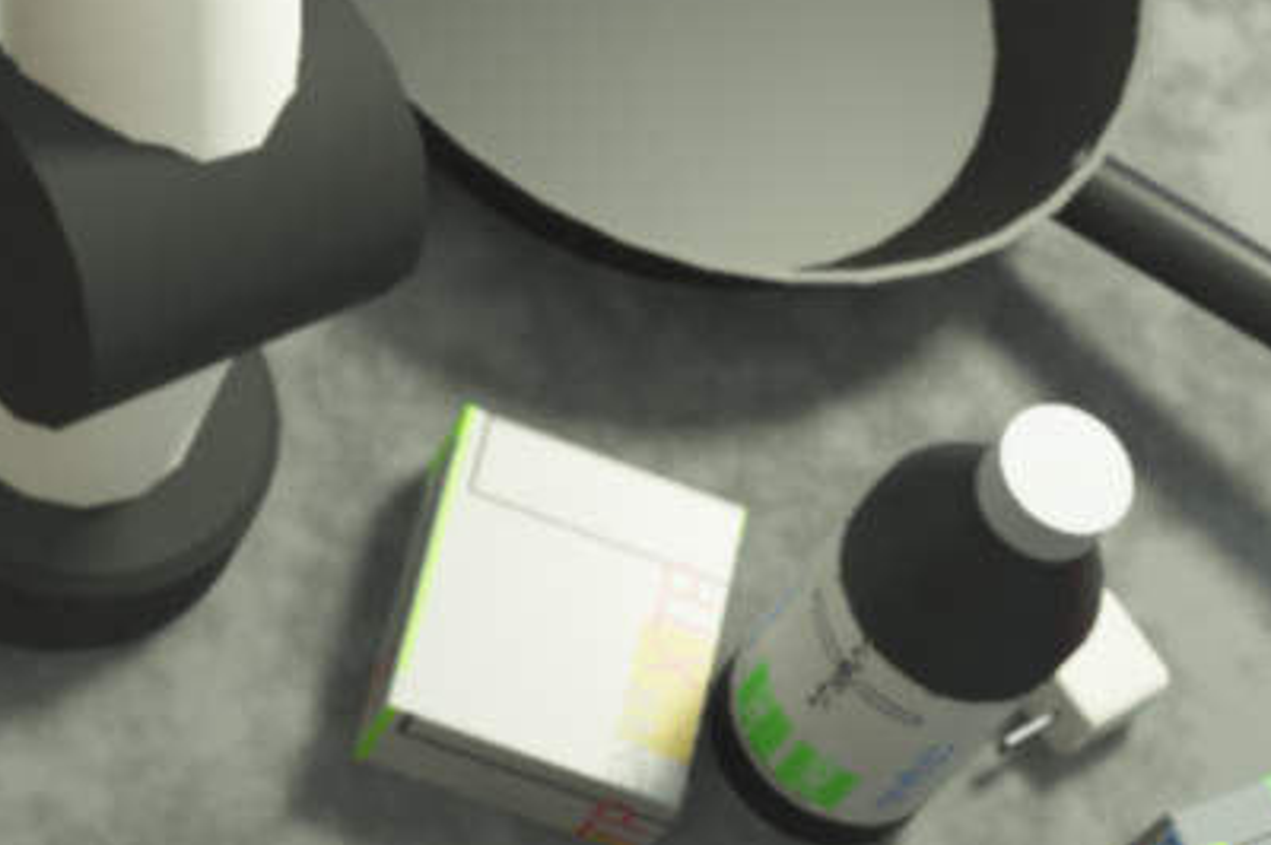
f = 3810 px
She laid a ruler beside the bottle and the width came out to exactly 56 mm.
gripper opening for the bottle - 56 mm
